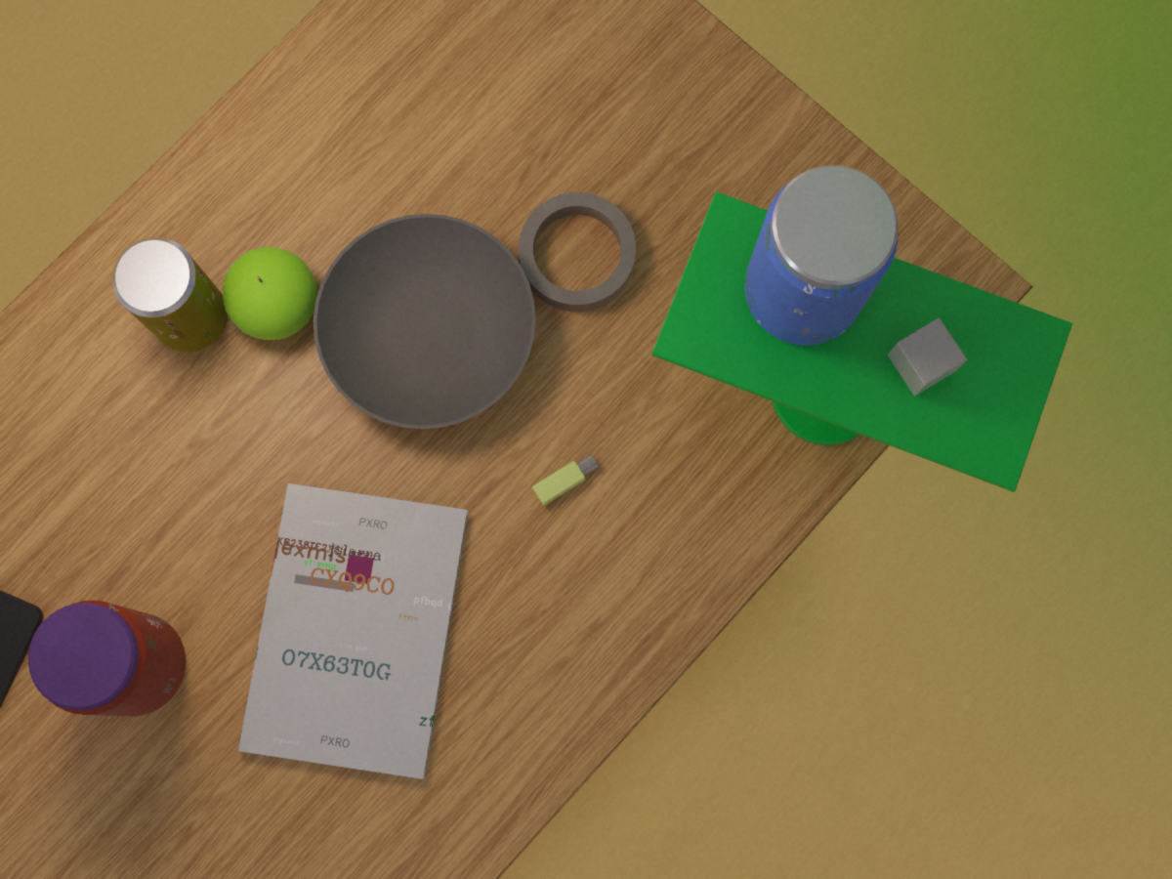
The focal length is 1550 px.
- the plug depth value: 1304 mm
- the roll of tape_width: 100 mm
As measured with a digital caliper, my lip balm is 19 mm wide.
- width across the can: 62 mm
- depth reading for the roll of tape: 1343 mm
